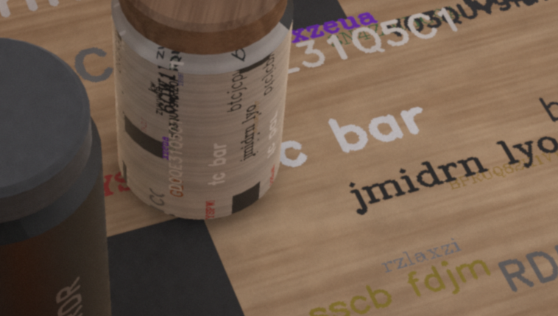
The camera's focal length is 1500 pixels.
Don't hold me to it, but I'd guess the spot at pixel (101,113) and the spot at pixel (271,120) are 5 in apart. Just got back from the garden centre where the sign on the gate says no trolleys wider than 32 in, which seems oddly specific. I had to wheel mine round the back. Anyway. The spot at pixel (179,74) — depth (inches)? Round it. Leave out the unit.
20
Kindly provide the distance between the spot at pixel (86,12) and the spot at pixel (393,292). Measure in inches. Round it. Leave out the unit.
7
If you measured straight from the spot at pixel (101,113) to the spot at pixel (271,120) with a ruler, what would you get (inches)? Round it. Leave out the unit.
4
